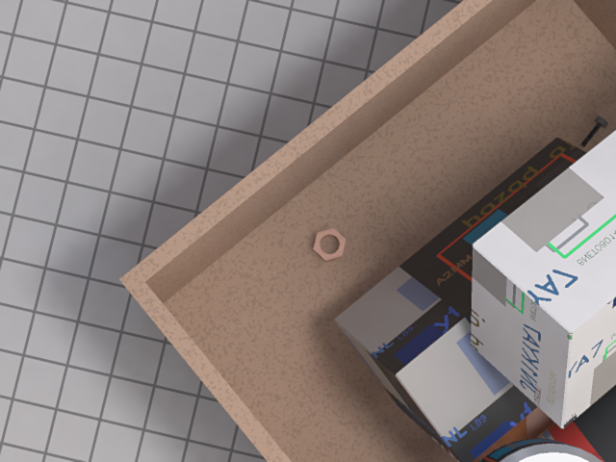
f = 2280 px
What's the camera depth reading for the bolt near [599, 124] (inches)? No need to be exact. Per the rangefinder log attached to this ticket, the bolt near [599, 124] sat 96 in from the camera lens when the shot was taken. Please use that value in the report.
96 in

